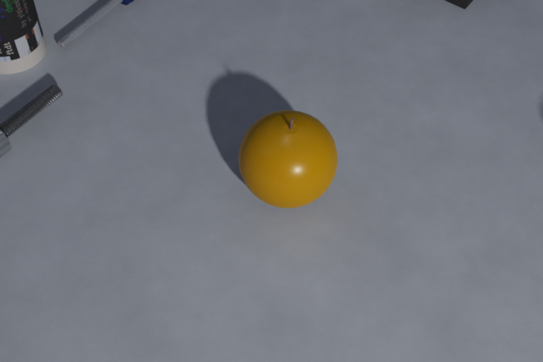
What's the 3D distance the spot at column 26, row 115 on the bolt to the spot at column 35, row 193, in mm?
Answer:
68
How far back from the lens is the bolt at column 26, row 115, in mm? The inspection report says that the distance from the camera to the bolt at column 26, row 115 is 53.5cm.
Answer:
535
